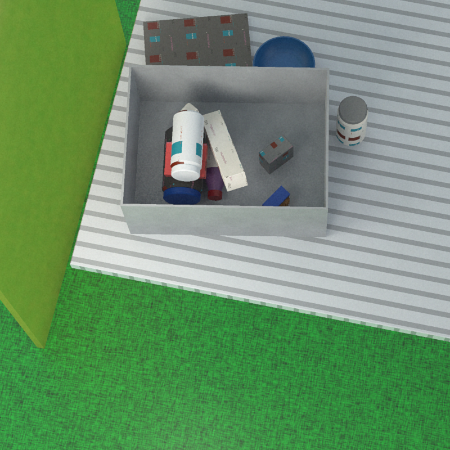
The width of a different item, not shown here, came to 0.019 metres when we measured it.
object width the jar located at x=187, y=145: 0.06 metres
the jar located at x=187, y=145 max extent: 0.14 metres
